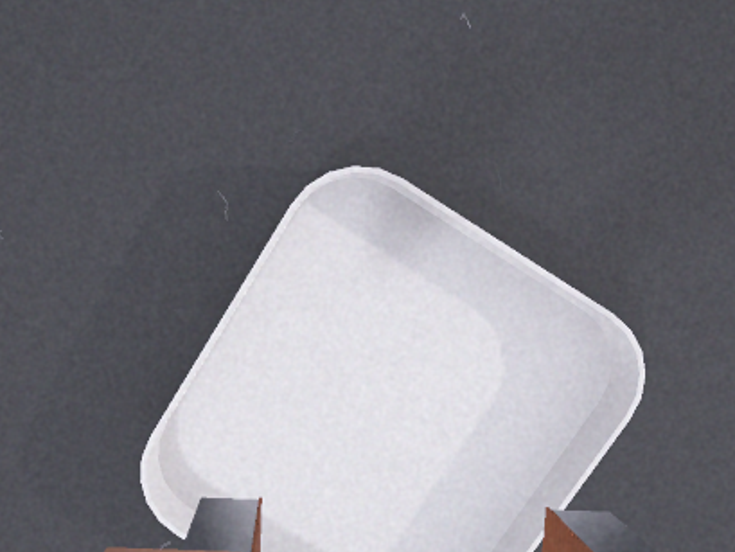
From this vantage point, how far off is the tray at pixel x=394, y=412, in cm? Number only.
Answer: 27.4
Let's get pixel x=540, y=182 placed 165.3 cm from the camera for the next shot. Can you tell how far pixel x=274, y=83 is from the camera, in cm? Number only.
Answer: 26.3
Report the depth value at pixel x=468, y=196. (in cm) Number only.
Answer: 27.4
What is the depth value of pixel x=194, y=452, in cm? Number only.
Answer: 26.7
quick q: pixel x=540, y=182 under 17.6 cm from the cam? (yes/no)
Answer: No
